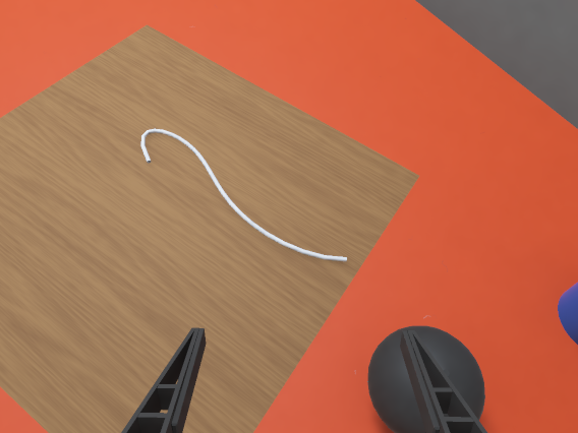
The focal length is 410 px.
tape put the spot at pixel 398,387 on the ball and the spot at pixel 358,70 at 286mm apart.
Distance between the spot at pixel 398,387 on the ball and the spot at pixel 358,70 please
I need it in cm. 28.6 centimeters.
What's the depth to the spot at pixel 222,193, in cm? 29.6 centimeters.
